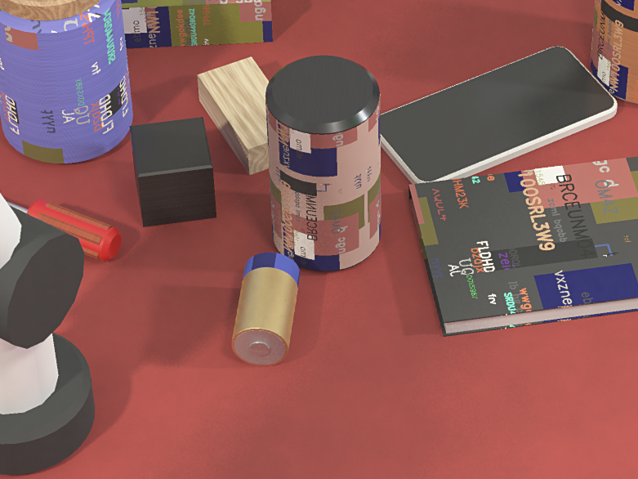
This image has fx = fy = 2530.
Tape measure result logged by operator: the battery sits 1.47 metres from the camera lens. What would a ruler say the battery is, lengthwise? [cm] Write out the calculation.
Distance ≈ 147.0 cm (your figure)
Endpoints: (256, 365), (275, 253)
Size in pixels = sqrt((275 - 256)^2 + (365 - 253)^2) = 114 px
True size = distance * size in pixels / focal length = 147.0 * 114 / 2530 = 6.6 cm
